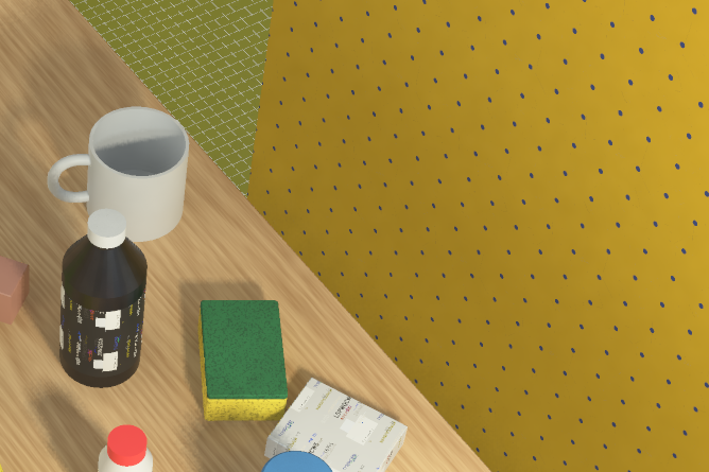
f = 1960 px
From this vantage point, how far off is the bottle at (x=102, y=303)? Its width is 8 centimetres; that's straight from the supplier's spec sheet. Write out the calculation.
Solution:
Actual size ≈ 8.0 cm (your figure)
Edges: (61, 297), (144, 299)
Size in the image = √((144 - 61)² + (299 - 297)²) = 83 px
Distance from the camera = focal length × actual size / size in the image = 1960 × 8.0 / 83 = 188.9 cm
